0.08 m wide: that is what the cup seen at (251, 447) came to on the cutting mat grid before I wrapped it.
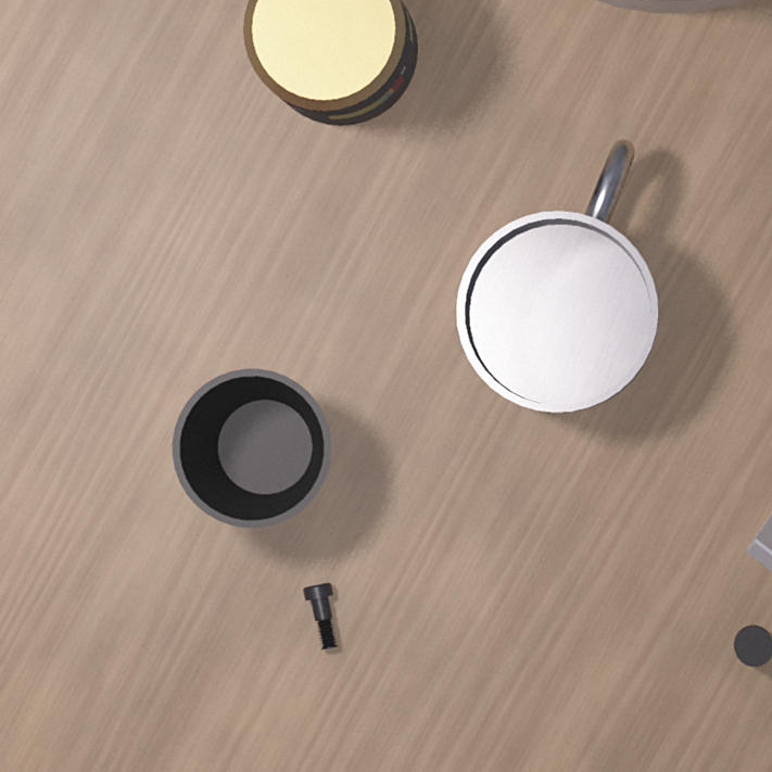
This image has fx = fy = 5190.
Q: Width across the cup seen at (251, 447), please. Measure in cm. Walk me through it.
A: Physical size = 8.0 cm (as stated)
No estimate is needed, so the answer is 8.0 cm.
